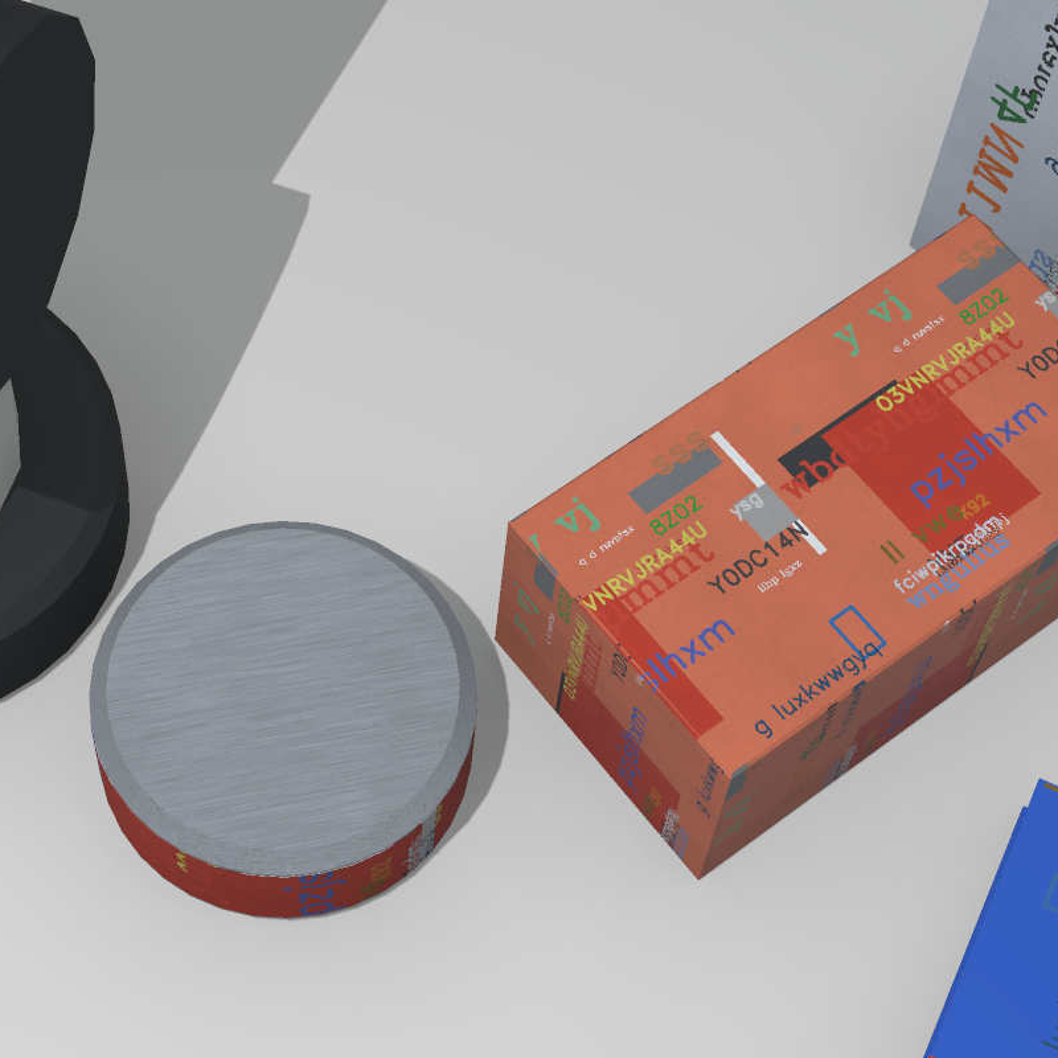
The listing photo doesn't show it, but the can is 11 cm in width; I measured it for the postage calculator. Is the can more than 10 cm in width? Yes.
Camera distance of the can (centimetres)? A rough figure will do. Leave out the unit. 78
